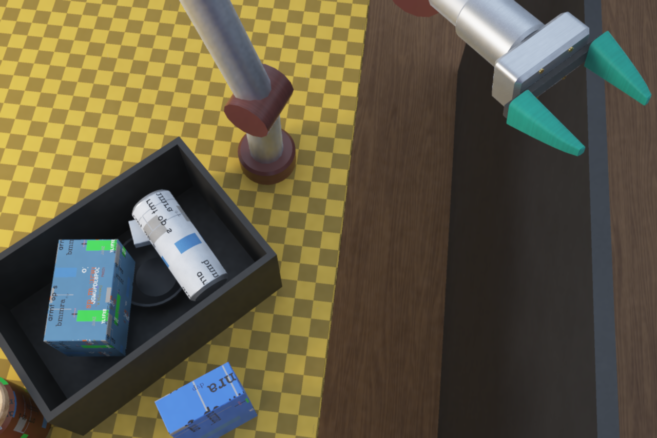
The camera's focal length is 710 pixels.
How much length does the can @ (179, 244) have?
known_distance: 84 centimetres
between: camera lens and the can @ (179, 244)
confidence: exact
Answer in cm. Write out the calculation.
Distance from the camera = 84.0 cm, as given
Edges: (146, 195), (212, 292)
Size in the image = √((212 − 146)² + (292 − 195)²) = 117 px
Real size = distance from the camera × size in the image / focal length = 84.0 × 117 / 710 = 13.8 cm
